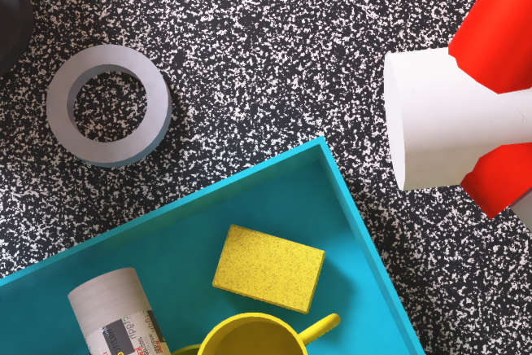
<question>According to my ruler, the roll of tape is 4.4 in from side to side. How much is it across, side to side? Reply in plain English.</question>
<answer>4.4 in wide.</answer>
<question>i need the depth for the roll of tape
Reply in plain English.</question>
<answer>31.8 in.</answer>
